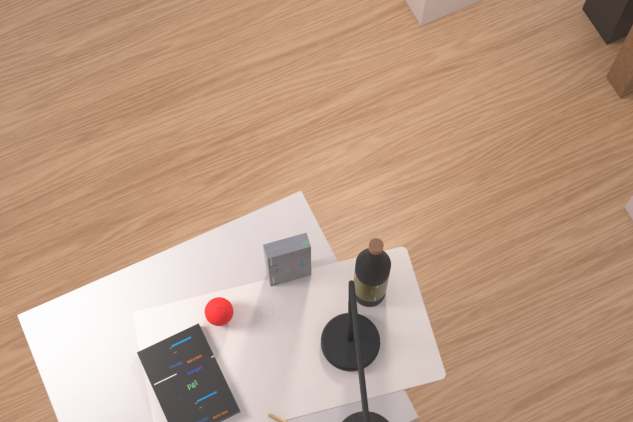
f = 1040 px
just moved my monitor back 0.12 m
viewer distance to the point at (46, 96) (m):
3.5
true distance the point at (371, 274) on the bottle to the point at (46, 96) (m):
1.7
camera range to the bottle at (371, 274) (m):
2.2
